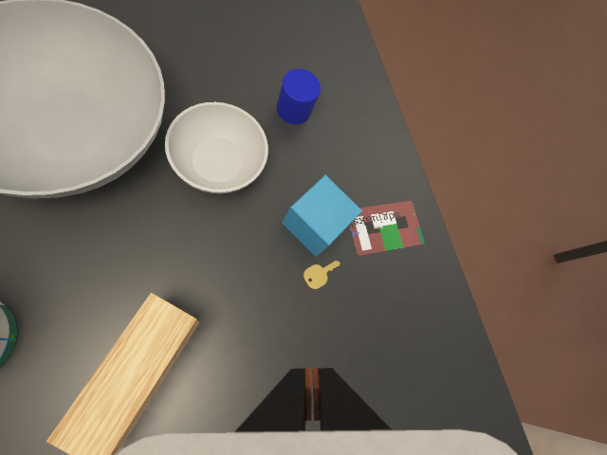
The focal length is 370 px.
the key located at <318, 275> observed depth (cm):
39
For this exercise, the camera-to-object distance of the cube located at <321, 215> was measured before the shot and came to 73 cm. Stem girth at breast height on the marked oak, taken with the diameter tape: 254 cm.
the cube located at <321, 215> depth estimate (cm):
73
